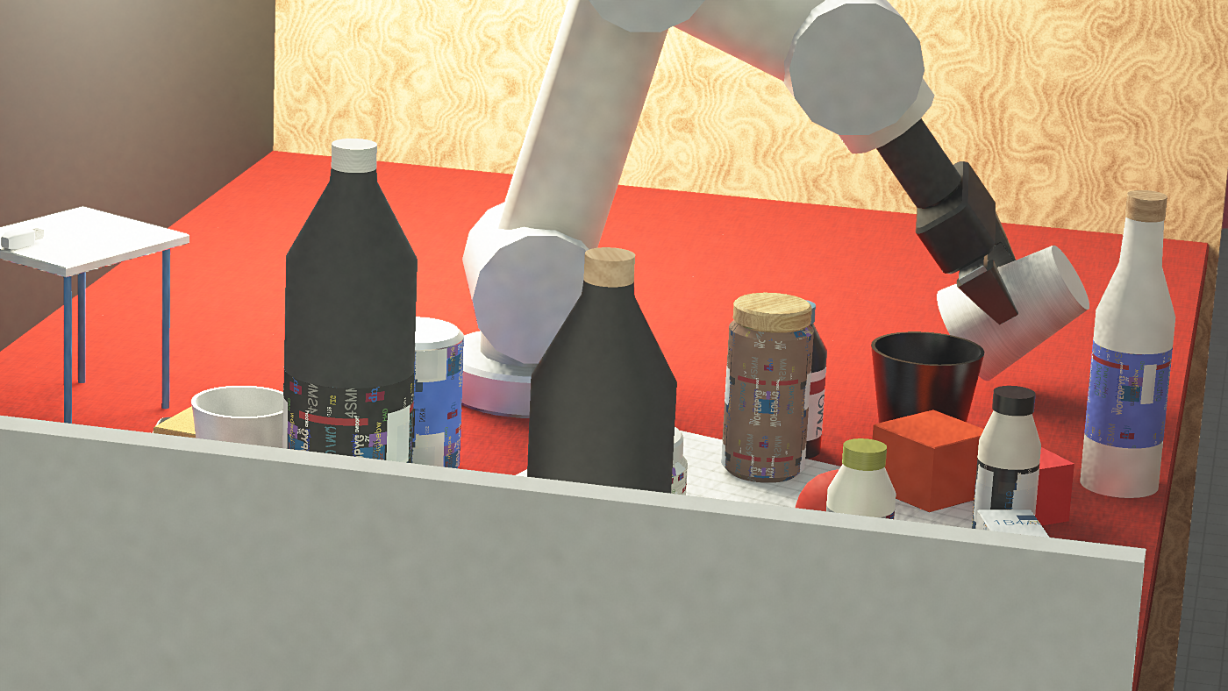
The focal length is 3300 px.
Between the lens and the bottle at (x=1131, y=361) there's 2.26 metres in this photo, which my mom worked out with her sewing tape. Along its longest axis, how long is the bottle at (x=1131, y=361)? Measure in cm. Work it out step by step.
Depth = 226.0 cm (your figure)
Edges: (1118, 496), (1147, 190)
Apparent size = √((1147 - 1118)² + (496 - 190)²) = 307 px
Actual size = depth × apparent size / focal length = 226.0 × 307 / 3300 = 21.0 cm
